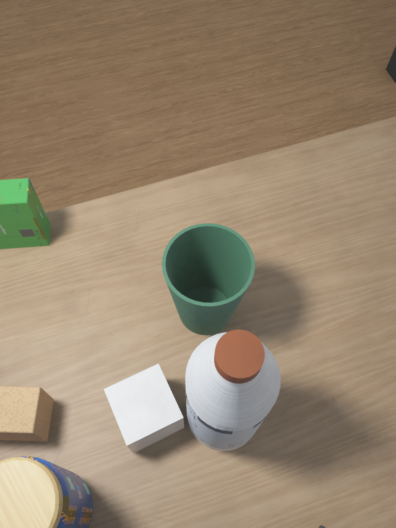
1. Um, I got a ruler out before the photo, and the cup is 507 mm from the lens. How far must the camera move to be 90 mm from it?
417 mm
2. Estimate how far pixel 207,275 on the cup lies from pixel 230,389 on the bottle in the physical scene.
197 mm
